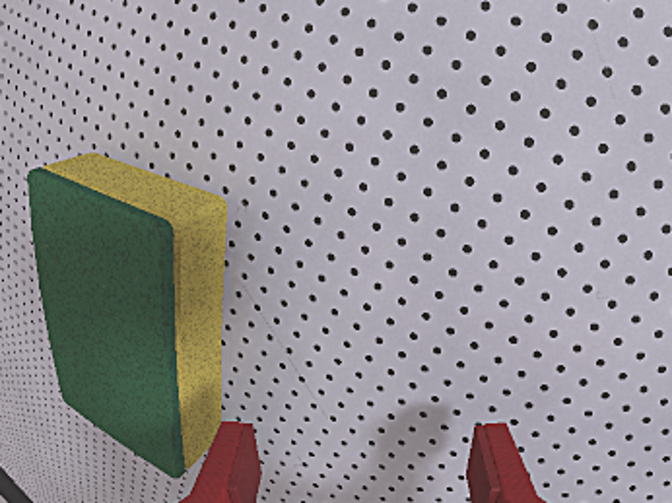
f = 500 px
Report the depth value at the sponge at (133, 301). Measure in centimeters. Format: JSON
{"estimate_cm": 15}
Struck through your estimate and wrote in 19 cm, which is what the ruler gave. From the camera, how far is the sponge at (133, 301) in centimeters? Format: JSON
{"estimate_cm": 19}
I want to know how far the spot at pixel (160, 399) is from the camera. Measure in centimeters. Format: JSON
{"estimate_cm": 21}
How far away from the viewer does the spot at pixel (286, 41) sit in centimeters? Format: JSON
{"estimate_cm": 17}
